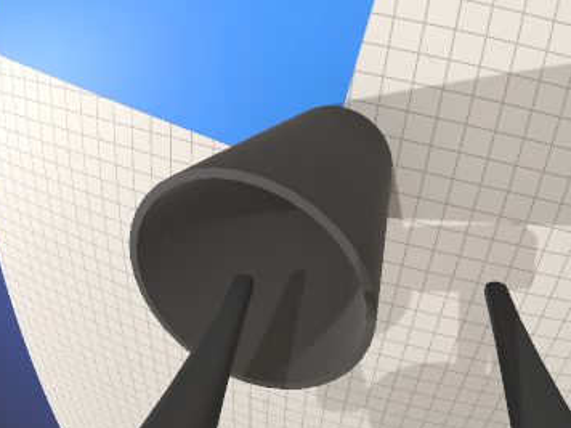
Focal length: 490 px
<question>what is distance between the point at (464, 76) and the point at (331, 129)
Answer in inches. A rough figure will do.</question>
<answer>3</answer>
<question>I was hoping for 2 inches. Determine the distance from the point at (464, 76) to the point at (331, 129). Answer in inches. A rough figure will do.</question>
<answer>3</answer>
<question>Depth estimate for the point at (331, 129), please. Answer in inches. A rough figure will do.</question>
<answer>7</answer>
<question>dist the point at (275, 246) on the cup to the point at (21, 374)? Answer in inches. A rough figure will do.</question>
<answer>100</answer>
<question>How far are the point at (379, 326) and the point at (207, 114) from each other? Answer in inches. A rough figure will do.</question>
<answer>6</answer>
